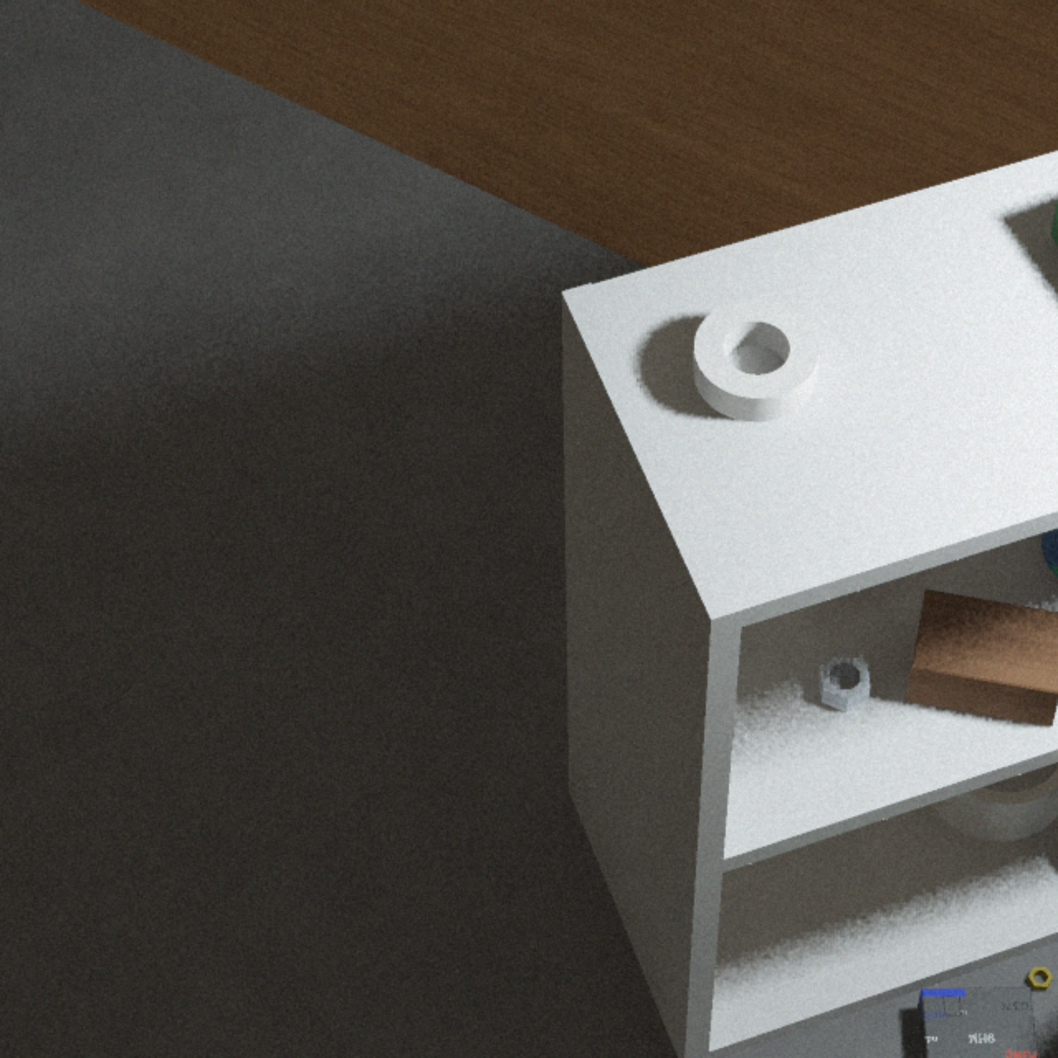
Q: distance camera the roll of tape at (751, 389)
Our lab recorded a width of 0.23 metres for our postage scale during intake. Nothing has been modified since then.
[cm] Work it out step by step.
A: Real span ≈ 5.9 cm
Edges: (693, 360), (817, 360)
Span in the image = 817 - 693 = 124 px
Focal length ≈ 3000 px
Distance = focal length · real span / span in the image = 3000 · 5.9 / 124 = 142.7 cm
